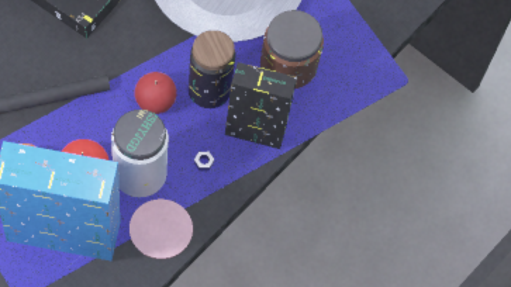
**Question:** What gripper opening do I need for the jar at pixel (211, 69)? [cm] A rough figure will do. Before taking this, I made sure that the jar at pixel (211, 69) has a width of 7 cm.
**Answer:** 7 cm

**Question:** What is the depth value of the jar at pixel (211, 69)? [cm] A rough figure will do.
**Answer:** 239 cm

